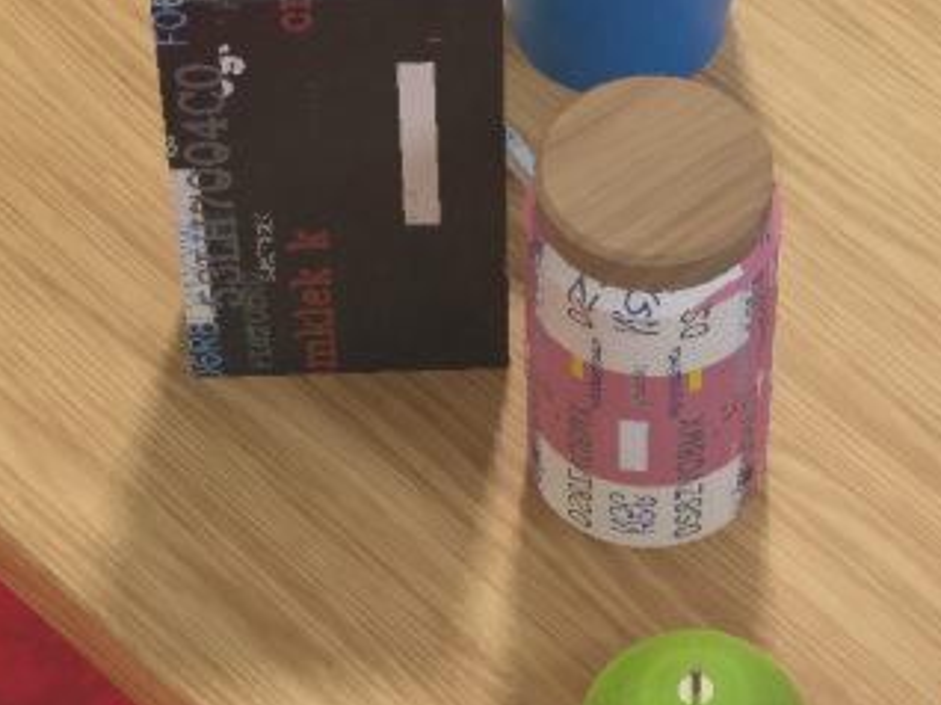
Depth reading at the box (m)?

Estimated at 1.215 metres.

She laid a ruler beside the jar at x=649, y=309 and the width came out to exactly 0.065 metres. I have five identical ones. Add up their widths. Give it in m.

That would be 0.325 metres.

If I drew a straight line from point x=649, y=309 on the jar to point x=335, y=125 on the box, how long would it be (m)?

0.102 metres

